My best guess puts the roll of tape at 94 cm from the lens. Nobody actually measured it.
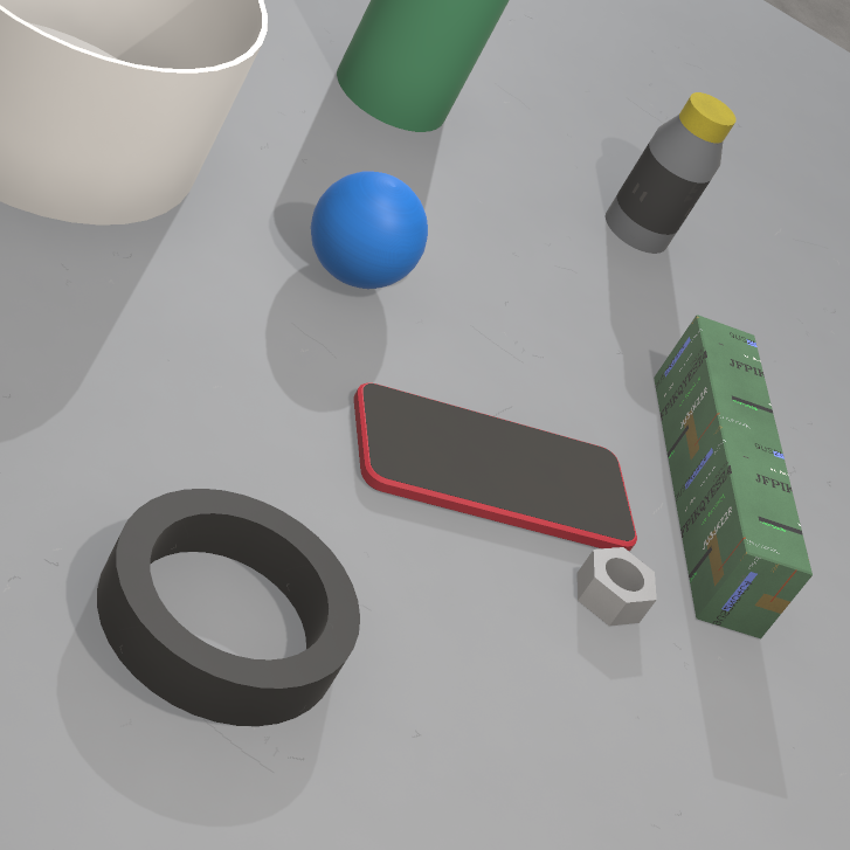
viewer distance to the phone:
93 cm
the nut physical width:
4 cm
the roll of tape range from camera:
74 cm
